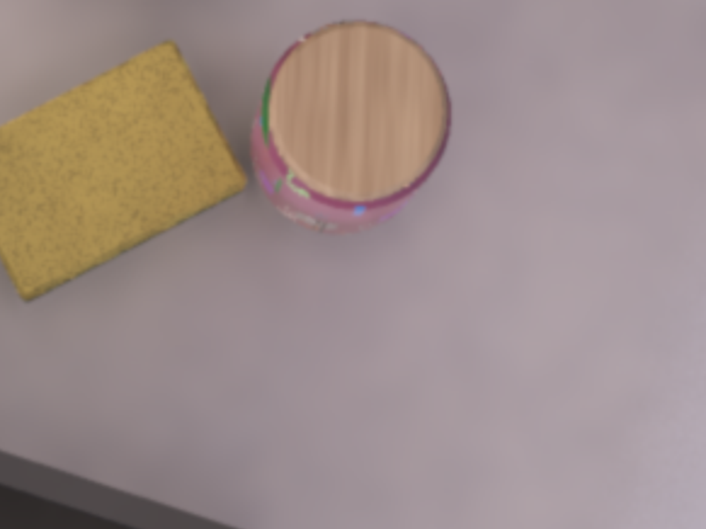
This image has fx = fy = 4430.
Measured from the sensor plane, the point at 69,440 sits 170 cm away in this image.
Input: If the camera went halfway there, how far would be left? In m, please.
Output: 0.85m
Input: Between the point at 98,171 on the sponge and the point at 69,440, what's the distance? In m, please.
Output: About 0.11m
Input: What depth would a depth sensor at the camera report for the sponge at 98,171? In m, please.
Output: About 1.68m
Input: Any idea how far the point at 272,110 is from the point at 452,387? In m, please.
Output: About 0.19m
